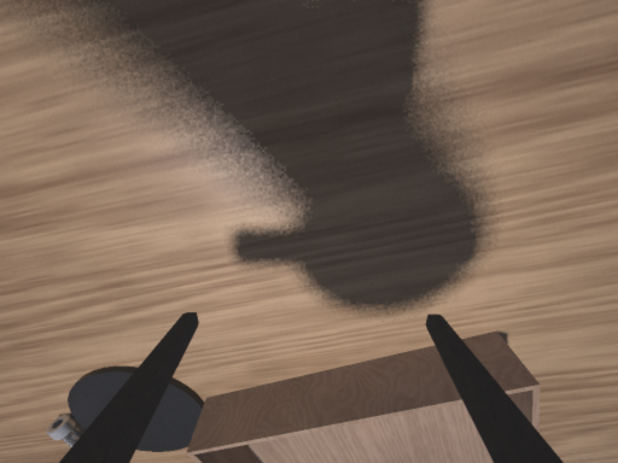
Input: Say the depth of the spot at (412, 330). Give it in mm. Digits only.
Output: 143
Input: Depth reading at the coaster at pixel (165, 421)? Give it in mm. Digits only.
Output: 176
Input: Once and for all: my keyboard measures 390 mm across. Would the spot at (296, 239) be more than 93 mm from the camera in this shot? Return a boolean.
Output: True
